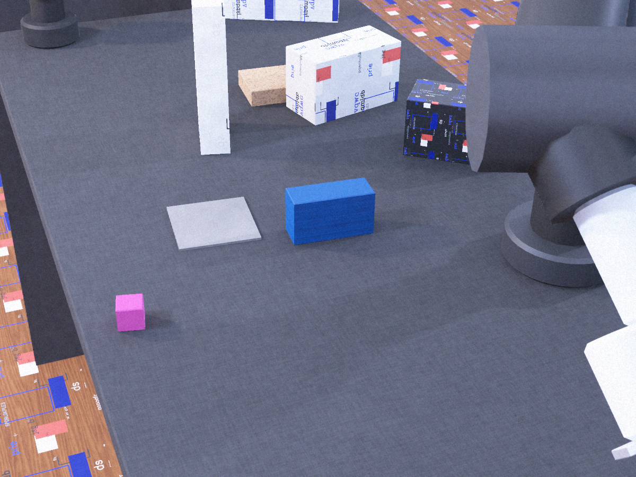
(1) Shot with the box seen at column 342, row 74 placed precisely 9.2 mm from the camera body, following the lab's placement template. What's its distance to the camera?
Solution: About 1245 mm, going by the photo. Is 9.2 mm a typo?
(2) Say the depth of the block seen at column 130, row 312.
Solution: roughly 891 mm
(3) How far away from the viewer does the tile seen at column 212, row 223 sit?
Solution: roughly 1054 mm
